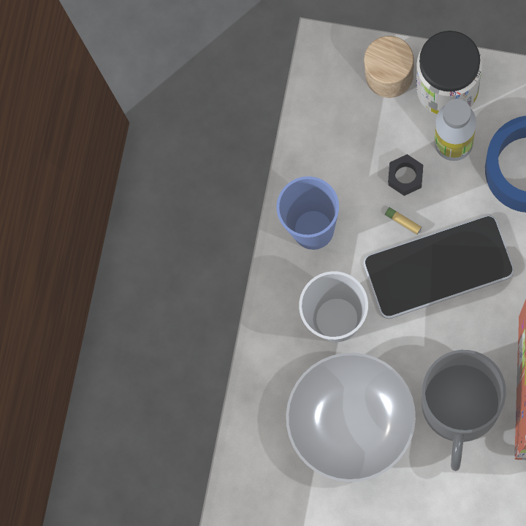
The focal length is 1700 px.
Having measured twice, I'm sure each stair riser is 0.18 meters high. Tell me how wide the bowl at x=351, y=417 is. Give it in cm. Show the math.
Distance ≈ 187.1 cm
Endpoints: (305, 371), (396, 462)
Apparent size = sqrt((396 - 305)^2 + (462 - 371)^2) = 129 px
Real size = distance * apparent size / focal length = 187.1 * 129 / 1700 = 14.2 cm
